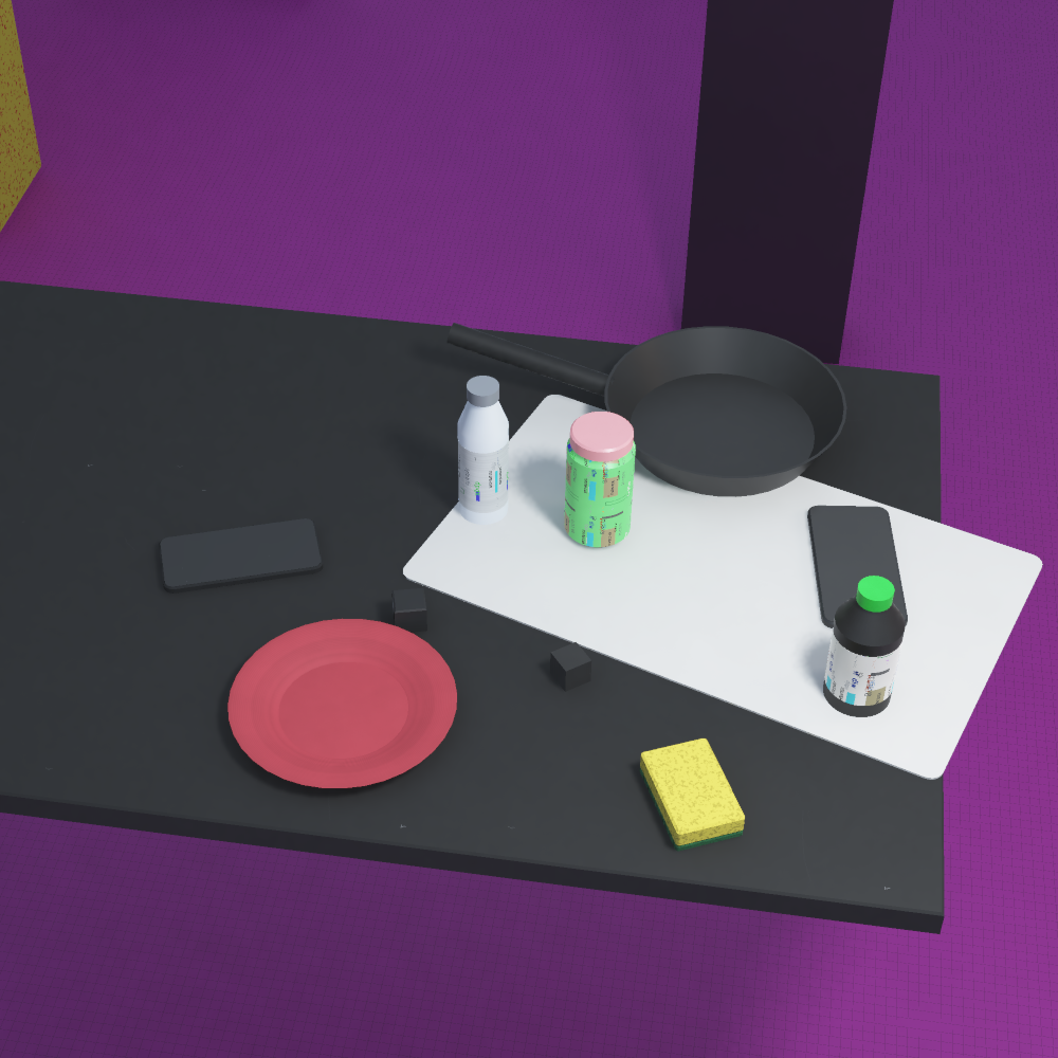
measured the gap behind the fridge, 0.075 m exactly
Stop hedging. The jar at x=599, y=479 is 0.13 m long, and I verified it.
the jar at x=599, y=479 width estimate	0.06 m.
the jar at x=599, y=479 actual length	0.13 m.
